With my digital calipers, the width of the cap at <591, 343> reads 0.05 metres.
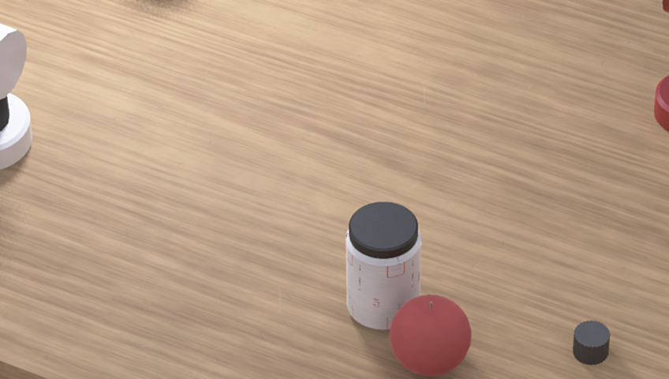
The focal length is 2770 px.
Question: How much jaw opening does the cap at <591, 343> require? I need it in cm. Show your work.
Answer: Real size ~ 5.0 cm (as stated)
So the width is 5.0 cm.
